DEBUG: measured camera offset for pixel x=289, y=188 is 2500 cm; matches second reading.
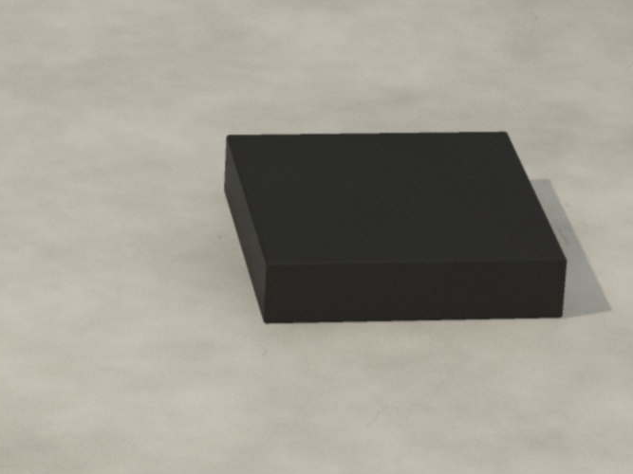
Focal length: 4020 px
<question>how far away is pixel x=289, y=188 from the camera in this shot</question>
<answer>I think there's been a mix-up: it looks like 128.9 cm, not 2500 cm.</answer>
